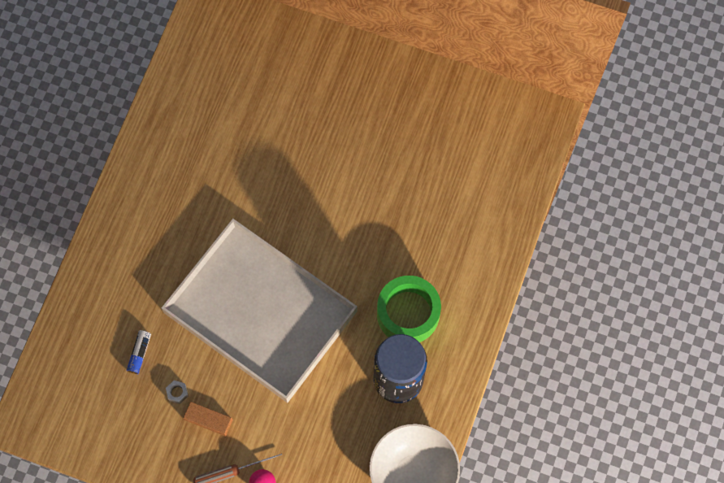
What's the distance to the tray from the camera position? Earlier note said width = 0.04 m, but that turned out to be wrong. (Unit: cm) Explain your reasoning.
True size ≈ 26.3 cm
Endpoints: (197, 263), (323, 355)
Size in the image = √((323 - 197)² + (355 - 263)²) = 156 px
Focal length ≈ 1390 px
Depth = focal length × true size / size in the image = 1390 × 26.3 / 156 = 234.3 cm
